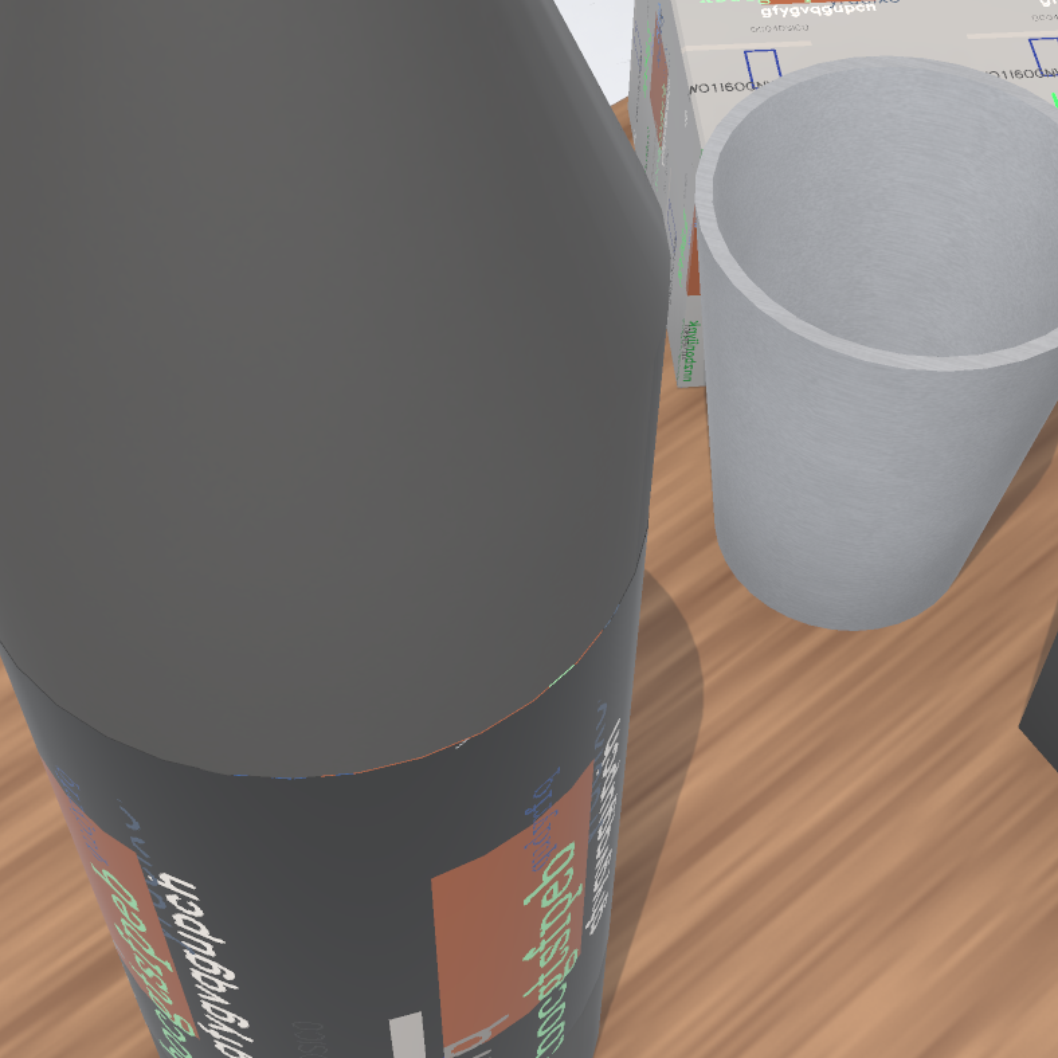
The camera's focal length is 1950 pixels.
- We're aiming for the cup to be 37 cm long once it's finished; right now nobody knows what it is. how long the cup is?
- About 10.6 cm
